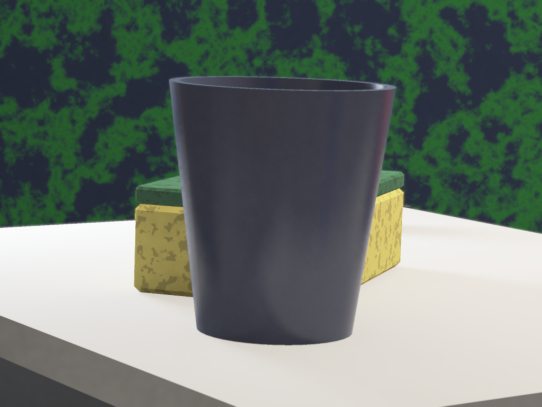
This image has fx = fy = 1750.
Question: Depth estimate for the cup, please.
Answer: Roughly 510 millimetres.

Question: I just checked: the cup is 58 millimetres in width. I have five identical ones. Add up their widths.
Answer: That would be 290 millimetres.

